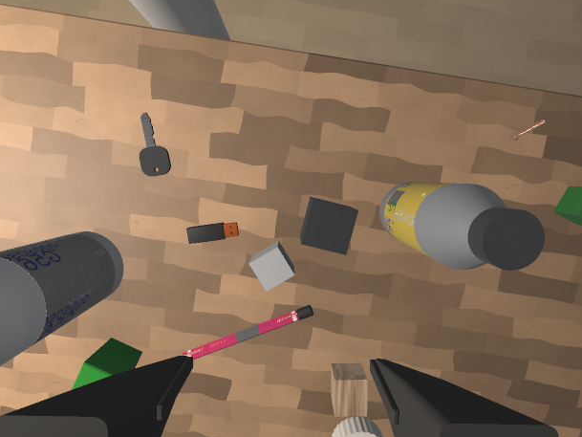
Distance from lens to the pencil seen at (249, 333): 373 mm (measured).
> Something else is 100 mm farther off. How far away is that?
473 mm
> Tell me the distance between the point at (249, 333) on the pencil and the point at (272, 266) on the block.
93 mm
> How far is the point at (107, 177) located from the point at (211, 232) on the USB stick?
133 mm
